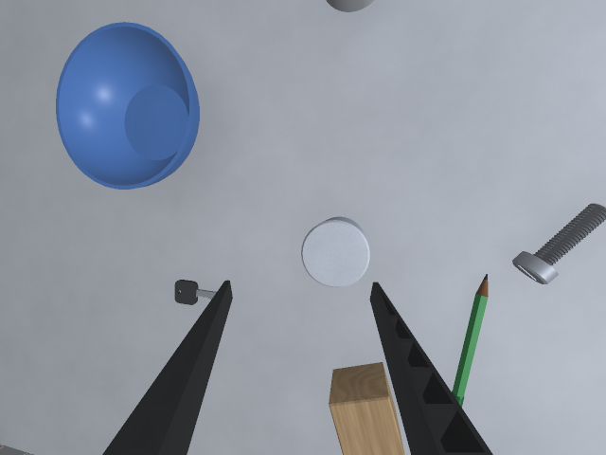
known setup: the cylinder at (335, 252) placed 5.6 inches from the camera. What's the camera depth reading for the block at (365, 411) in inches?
6.2 inches
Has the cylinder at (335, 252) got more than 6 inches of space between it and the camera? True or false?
false
